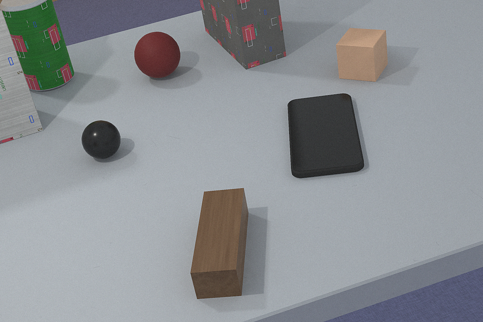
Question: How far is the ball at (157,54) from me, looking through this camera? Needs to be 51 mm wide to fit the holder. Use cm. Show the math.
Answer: Actual span: about 5.8 cm
Endpoints: (134, 54), (180, 54)
Span in pixels = 180 - 134 = 46 px
Focal length: about 760 px
Depth = focal length * actual span / span in pixels = 760 * 5.8 / 46 = 95.8 cm
